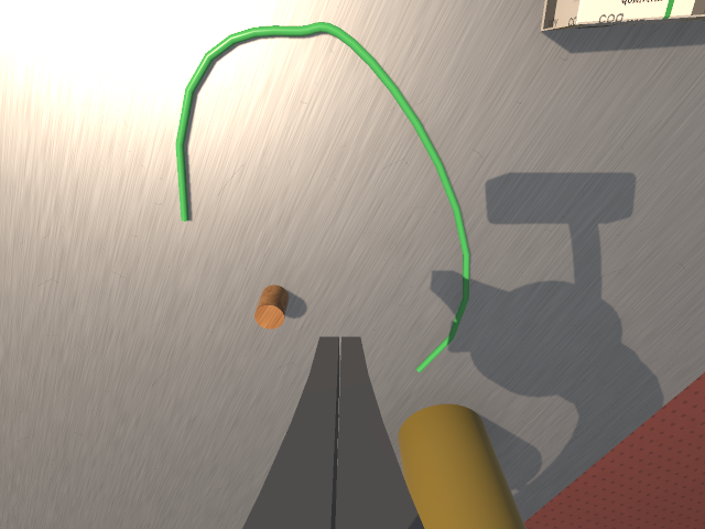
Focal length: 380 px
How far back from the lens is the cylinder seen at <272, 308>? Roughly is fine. 23cm.
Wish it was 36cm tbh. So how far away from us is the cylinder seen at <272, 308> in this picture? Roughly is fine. 23cm.
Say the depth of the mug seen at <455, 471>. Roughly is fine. 25cm.
